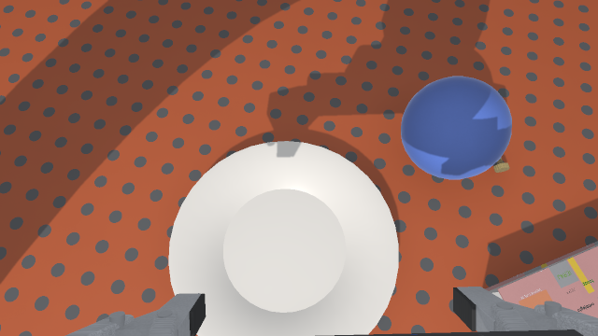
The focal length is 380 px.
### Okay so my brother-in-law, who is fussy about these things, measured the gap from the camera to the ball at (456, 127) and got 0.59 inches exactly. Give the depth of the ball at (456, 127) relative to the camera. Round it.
I think there's been a mix-up: it looks like 8 inches, not 0.59 inches.

